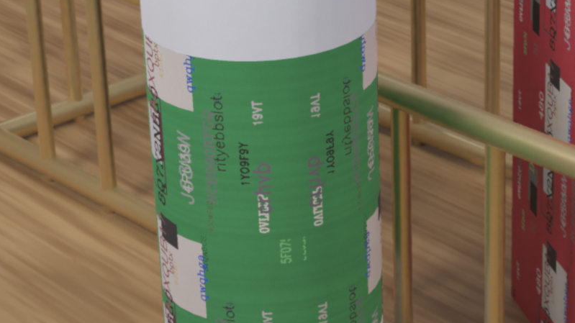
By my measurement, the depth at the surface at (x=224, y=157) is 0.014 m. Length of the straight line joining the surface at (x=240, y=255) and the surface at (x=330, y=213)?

0.032 m

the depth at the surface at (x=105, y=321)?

0.769 m

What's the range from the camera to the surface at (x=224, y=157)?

0.014 m can't be right. It looks like about 0.622 m.

